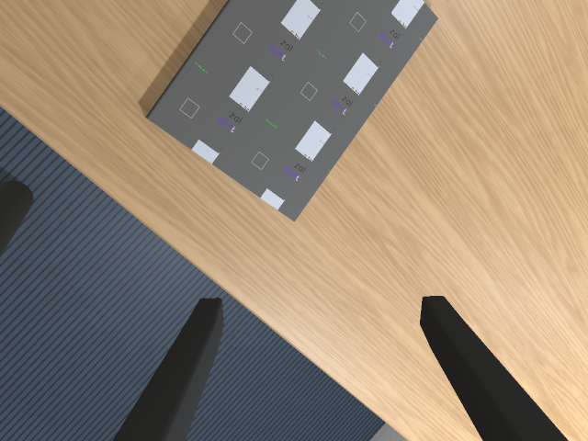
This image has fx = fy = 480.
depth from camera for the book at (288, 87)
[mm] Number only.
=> 425
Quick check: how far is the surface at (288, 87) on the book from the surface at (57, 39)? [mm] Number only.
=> 186
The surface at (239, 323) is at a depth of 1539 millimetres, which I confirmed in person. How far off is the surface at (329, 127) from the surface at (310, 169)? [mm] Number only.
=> 43
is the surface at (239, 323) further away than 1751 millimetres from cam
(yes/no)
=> No
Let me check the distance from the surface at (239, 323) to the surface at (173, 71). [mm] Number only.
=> 1232
